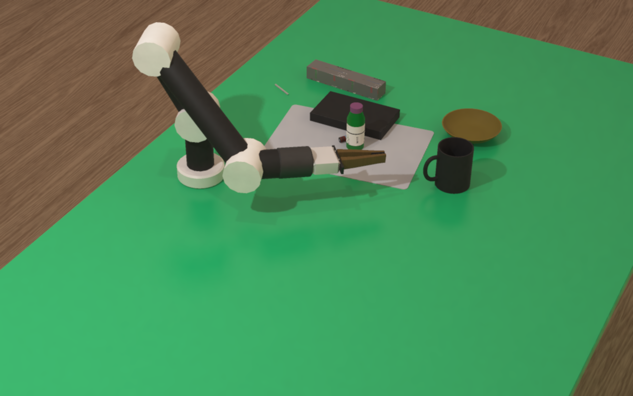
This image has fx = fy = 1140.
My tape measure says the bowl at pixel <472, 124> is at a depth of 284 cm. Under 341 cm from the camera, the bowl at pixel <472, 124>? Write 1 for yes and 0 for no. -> 1
